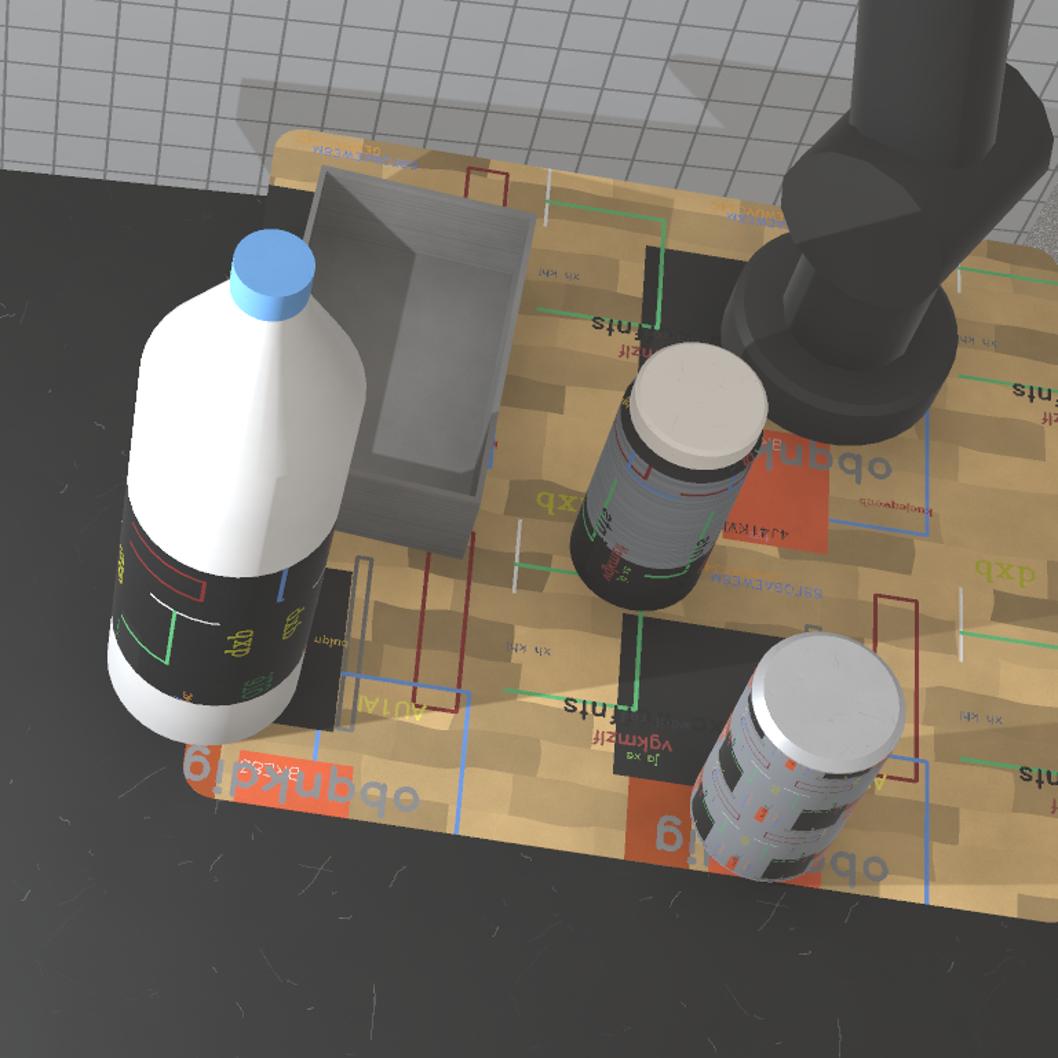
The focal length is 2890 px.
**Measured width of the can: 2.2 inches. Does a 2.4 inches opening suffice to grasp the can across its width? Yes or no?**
Yes

